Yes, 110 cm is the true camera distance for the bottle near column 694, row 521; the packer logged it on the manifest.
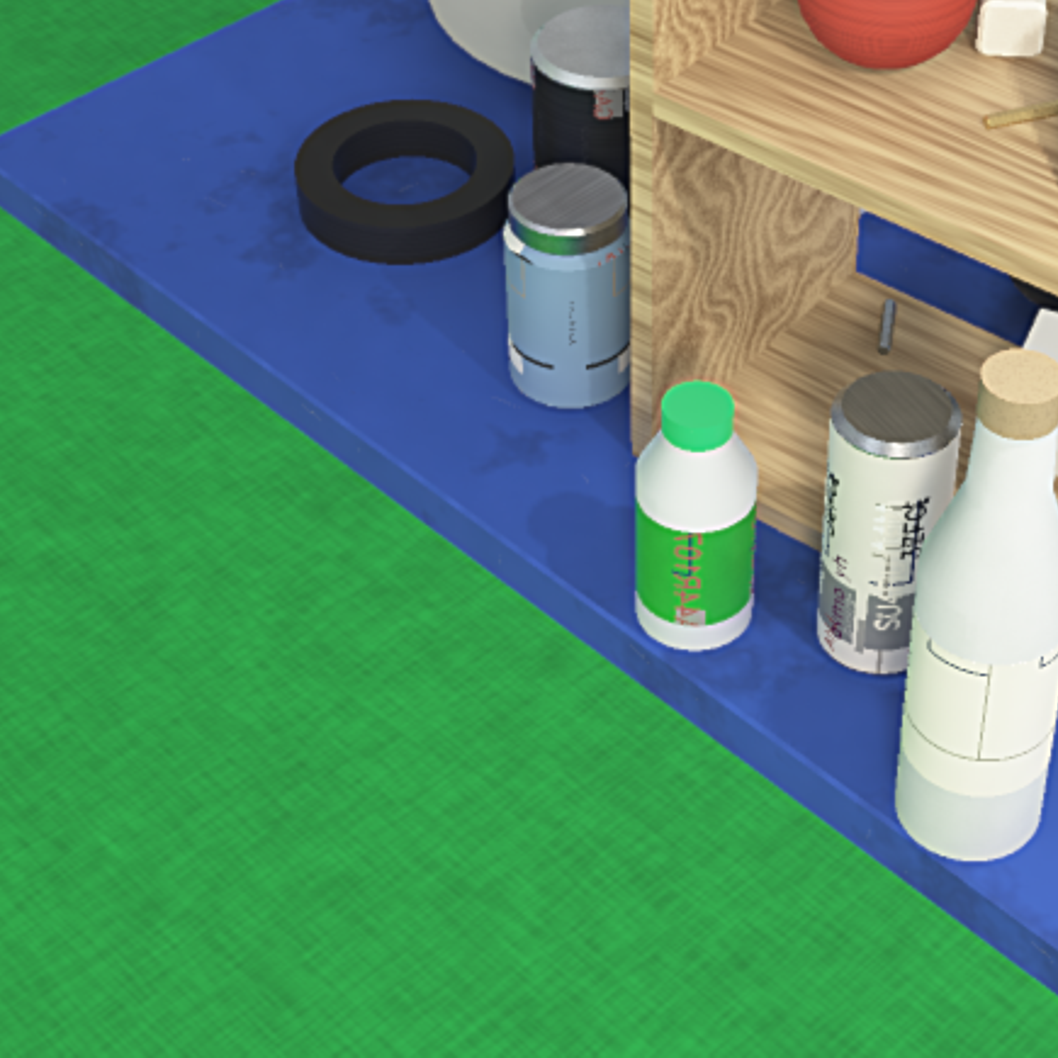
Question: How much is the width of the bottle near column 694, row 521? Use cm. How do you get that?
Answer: Distance from the camera = 110.0 cm (given)
Edges: (636, 515), (755, 515)
Size in pixels = 755 - 636 = 119 px
Focal length ~ 2580 px
Physical size = distance from the camera * size in pixels / focal length = 110.0 * 119 / 2580 = 5.1 cm
